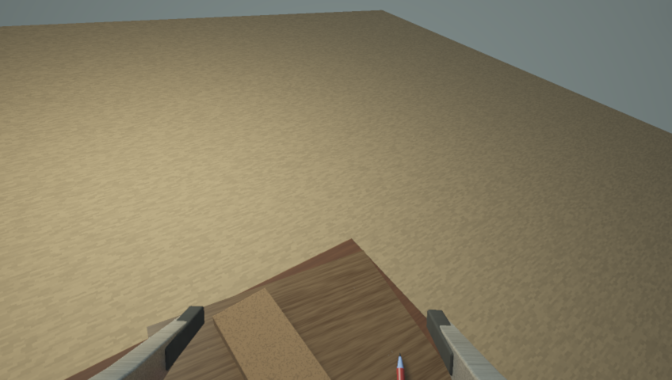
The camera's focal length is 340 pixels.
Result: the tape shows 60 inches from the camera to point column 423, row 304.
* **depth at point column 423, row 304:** 60 inches
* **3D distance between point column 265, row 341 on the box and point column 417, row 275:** 52 inches
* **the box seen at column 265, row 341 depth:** 17 inches
